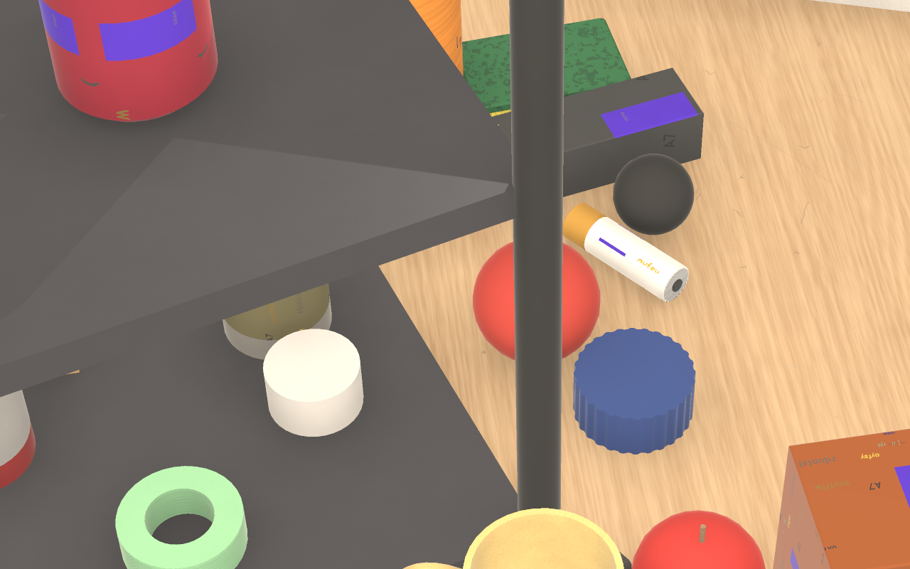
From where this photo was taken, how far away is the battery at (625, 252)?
1.1 m

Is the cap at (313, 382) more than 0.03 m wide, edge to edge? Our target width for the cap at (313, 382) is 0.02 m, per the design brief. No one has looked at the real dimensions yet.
yes

